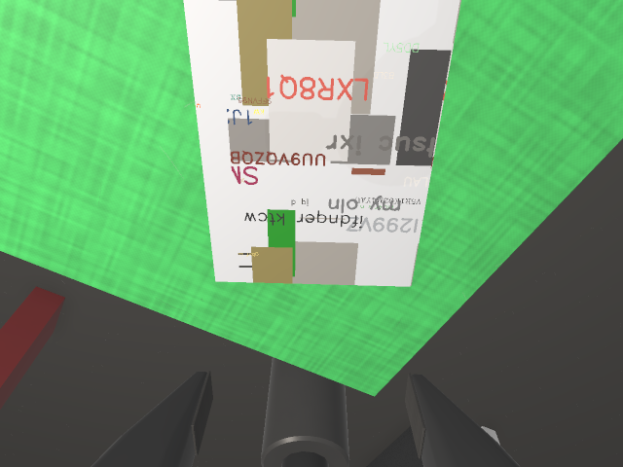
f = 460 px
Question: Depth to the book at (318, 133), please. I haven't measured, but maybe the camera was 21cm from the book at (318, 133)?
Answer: Roughly 28.2cm

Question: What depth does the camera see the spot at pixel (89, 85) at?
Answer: Roughly 28.4cm

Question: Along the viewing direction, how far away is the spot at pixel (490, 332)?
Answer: Roughly 149cm

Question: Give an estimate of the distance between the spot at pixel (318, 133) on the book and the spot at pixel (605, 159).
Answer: Roughly 116.1cm

